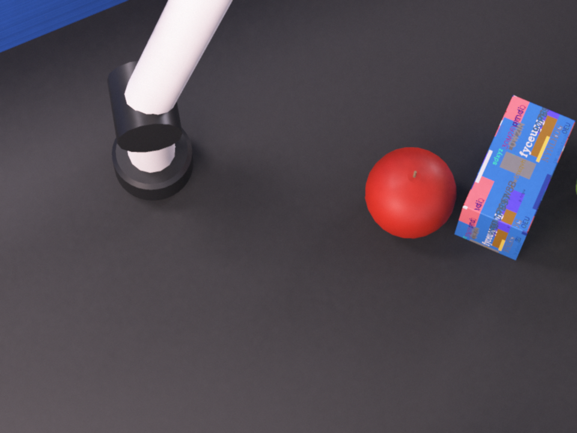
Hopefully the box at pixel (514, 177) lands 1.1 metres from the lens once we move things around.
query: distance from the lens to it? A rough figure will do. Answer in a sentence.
I'd estimate 1.5 metres.
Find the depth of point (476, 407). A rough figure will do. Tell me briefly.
1.4 metres.
